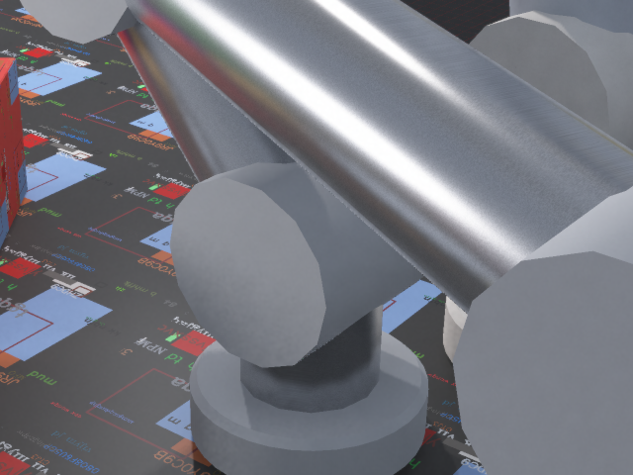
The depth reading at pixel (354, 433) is 62.2 cm.
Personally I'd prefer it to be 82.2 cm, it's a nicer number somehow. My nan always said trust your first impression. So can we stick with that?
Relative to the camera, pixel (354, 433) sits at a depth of 62.2 cm.
